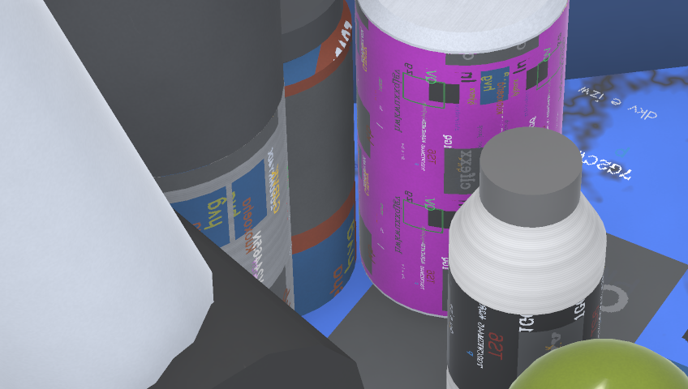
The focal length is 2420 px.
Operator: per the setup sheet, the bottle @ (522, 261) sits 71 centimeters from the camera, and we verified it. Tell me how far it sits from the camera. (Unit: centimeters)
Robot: 71 centimeters
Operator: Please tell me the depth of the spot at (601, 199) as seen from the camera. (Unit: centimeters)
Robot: about 84.2 centimeters
